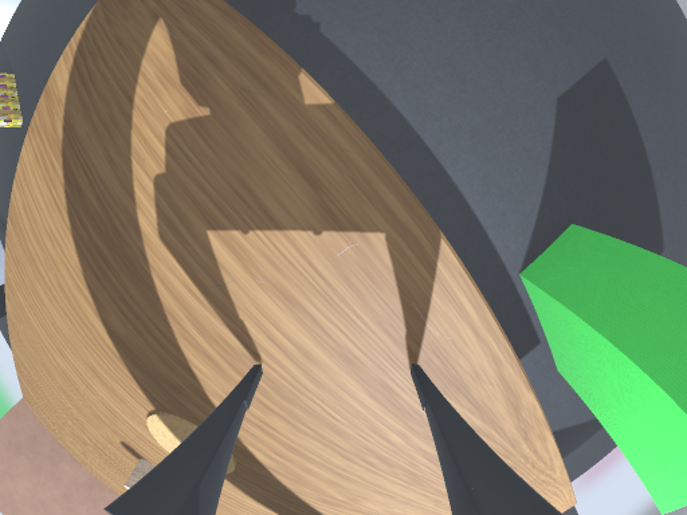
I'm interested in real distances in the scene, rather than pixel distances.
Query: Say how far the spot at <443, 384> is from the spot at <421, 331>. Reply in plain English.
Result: About 4.8cm apart.
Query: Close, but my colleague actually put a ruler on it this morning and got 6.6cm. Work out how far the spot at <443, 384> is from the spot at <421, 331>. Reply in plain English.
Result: No need to estimate: it's 6.6cm.
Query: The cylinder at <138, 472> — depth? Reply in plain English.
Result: Depth: 28.4cm.
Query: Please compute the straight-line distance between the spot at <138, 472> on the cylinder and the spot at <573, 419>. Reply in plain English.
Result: 332cm
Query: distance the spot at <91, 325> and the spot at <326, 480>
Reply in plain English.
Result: 36.2cm
